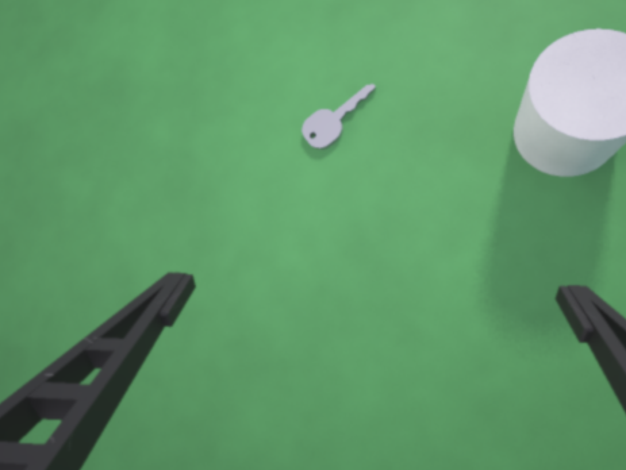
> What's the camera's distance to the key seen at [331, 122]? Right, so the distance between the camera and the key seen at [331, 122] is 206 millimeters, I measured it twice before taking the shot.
206 millimeters
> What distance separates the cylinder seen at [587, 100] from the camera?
128 millimeters
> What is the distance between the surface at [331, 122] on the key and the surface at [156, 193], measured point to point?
115 millimeters
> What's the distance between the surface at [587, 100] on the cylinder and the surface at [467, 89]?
67 millimeters
